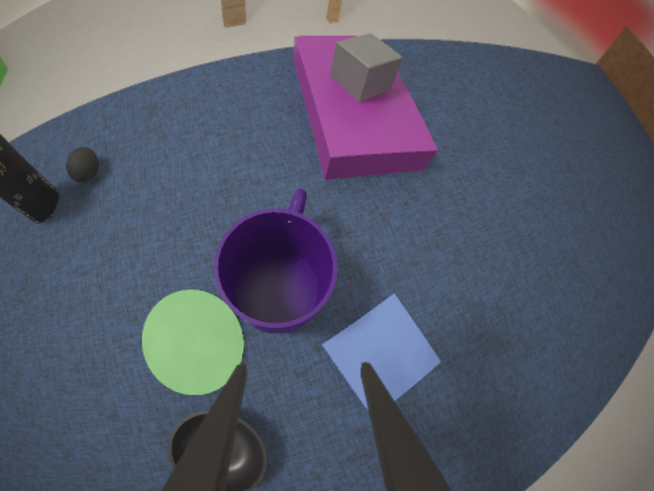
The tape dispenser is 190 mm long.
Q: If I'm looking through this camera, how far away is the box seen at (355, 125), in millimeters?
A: 309 mm.
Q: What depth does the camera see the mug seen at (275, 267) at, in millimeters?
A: The depth is 287 mm.
